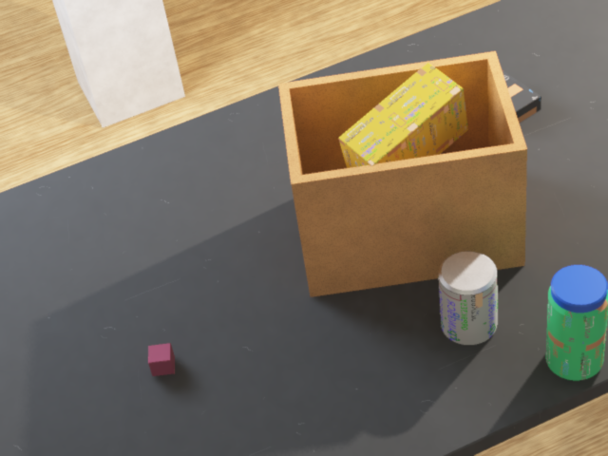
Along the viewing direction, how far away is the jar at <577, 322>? About 1.52 metres.
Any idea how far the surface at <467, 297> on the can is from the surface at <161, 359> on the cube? They're about 0.41 metres apart.
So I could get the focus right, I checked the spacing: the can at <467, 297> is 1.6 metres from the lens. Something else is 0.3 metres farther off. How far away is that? That comes to 1.9 metres.
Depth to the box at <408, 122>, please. 1.63 metres from the camera.
